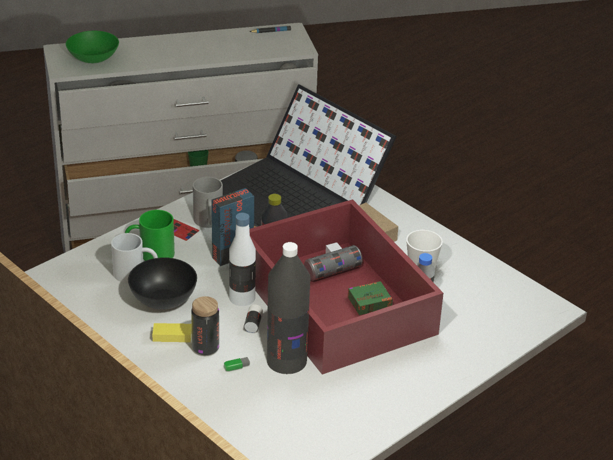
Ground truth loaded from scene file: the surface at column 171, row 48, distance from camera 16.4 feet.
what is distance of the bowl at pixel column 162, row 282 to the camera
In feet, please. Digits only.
12
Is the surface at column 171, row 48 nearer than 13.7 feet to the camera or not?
No.
